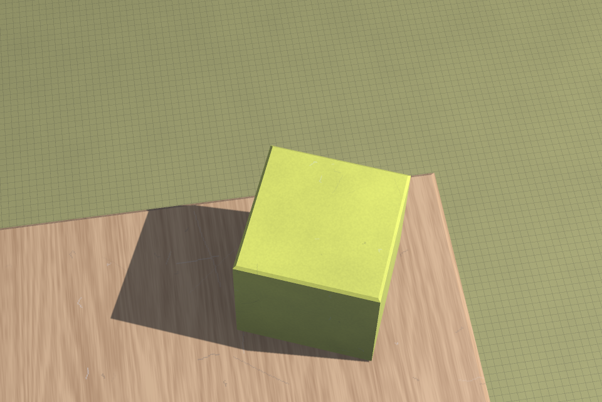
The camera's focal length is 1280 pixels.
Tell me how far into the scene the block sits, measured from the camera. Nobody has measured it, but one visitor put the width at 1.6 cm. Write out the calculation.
True size ~ 5.4 cm
Edges: (243, 233), (392, 268)
Size in the image = sqrt((392 - 243)**2 + (268 - 233)**2) = 153 px
Depth = focal length * true size / size in the image = 1280 * 5.4 / 153 = 45.2 cm
